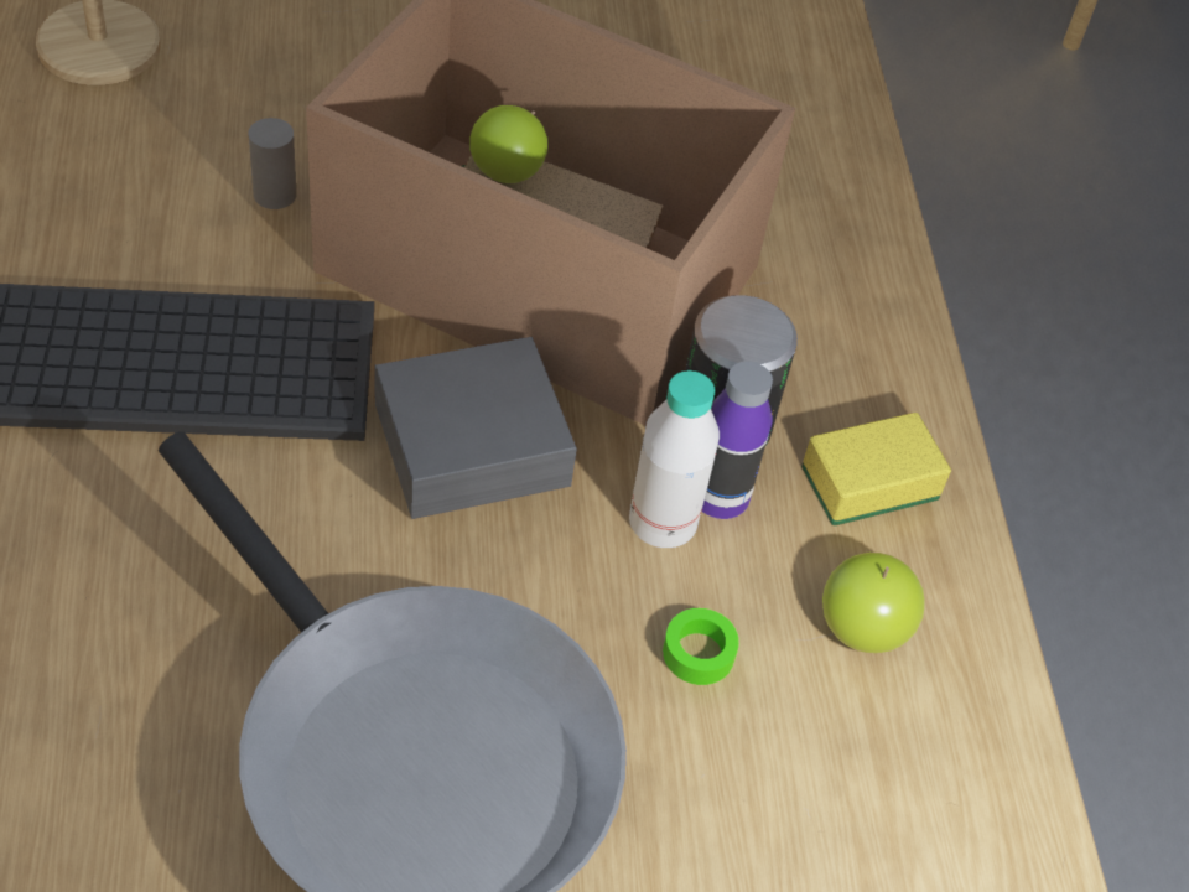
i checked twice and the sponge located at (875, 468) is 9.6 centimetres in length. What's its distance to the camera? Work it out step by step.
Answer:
Physical size ≈ 9.6 cm (your figure)
Edge pixels: (811, 484), (940, 451)
Size in pixels = sqrt((940 - 811)^2 + (484 - 451)^2) = 133 px
Focal length ≈ 1750 px
Depth = focal length * physical size / size in pixels = 1750 * 9.6 / 133 = 126.3 cm
